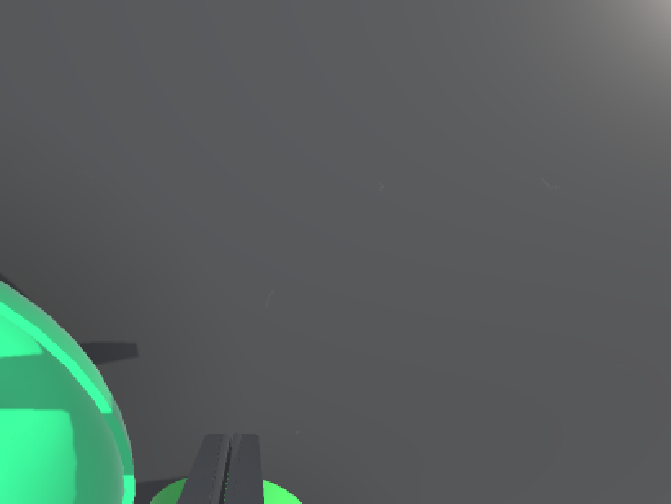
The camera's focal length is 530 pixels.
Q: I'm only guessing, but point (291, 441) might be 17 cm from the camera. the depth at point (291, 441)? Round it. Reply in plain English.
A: Somewhere near 19 cm.
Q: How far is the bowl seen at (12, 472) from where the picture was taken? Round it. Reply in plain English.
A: Roughly 18 cm from the viewpoint.
